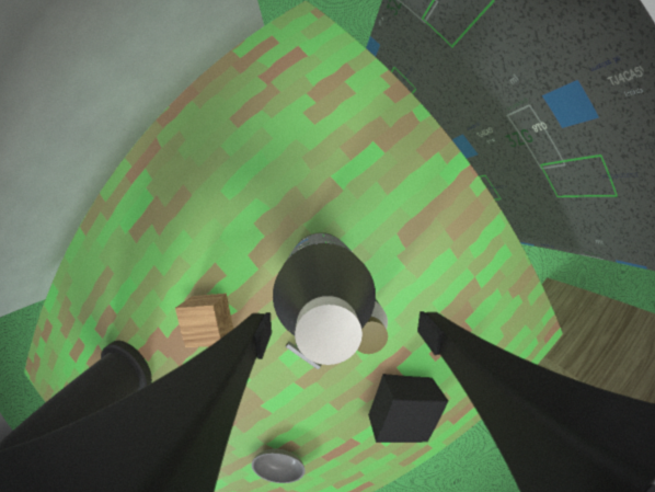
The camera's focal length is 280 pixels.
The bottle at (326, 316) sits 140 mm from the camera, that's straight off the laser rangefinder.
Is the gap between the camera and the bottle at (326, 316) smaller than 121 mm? No.
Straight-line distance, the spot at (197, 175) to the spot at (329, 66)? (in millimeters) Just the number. 240
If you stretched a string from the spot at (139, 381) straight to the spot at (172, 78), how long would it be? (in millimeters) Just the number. 631
